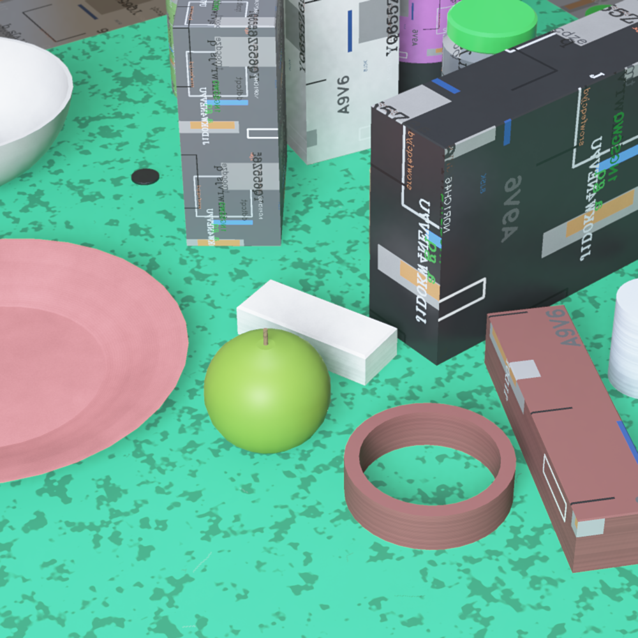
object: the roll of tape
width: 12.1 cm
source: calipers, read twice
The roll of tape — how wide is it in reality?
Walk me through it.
Physical size ≈ 12.1 cm (as stated)
So the width is 12.1 cm.
